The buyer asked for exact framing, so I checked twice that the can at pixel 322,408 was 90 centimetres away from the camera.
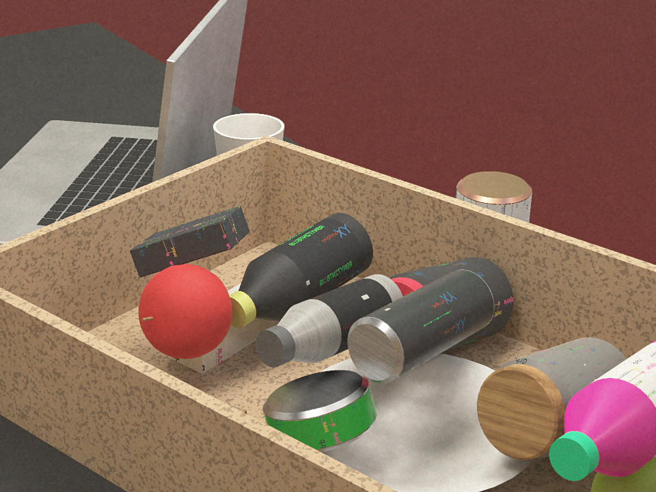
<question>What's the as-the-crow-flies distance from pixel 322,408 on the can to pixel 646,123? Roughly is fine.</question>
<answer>292 centimetres</answer>
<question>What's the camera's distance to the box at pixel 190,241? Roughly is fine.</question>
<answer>103 centimetres</answer>
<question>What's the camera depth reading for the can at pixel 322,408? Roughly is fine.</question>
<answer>90 centimetres</answer>
